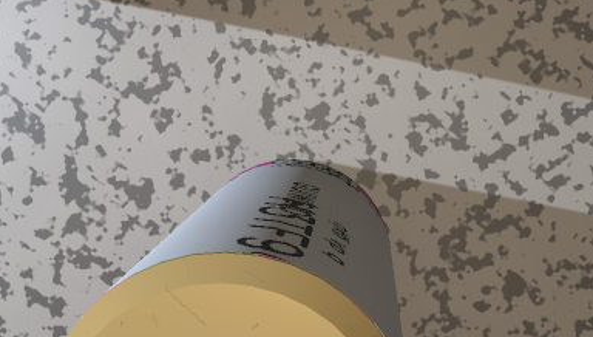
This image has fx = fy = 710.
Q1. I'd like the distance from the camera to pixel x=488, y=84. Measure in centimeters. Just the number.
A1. 23.1

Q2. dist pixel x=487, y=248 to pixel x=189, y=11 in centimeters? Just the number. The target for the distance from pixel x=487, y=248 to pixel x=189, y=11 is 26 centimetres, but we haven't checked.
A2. 12.8

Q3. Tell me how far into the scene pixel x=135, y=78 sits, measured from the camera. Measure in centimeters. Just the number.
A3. 24.2

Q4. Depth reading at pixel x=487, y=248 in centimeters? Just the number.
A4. 23.9

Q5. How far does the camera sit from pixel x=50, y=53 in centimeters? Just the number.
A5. 24.3

